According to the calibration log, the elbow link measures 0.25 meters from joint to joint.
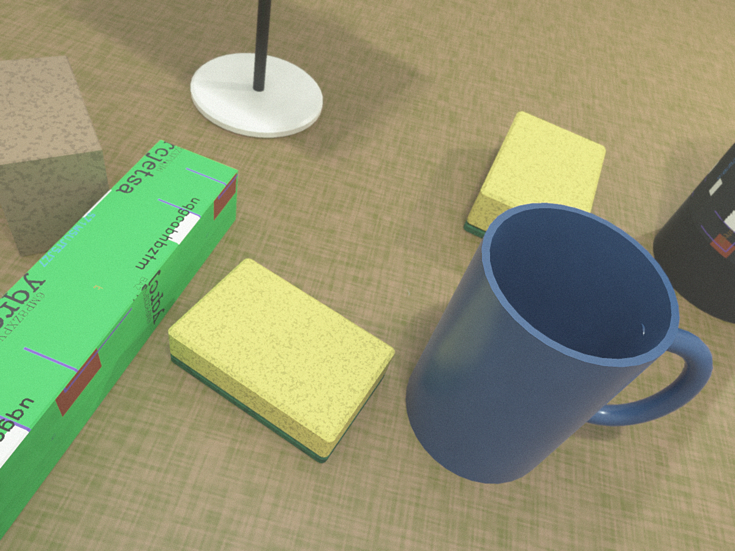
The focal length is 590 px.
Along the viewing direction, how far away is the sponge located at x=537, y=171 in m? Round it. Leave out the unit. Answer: 0.37
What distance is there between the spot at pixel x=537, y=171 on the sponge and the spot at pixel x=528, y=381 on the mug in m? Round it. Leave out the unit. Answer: 0.2
